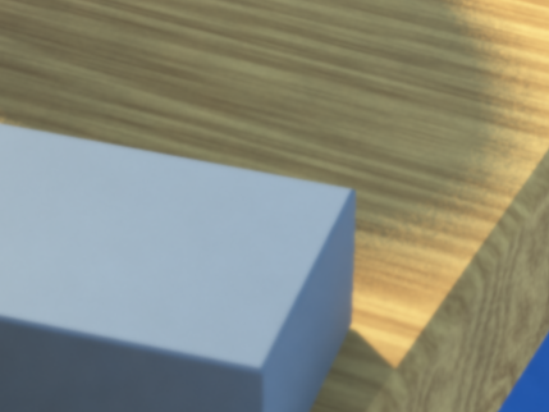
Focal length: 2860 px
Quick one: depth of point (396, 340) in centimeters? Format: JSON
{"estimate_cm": 32.1}

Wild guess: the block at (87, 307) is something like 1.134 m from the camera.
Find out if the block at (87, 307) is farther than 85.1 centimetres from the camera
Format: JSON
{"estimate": false}

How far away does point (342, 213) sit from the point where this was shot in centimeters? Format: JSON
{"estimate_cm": 30.8}

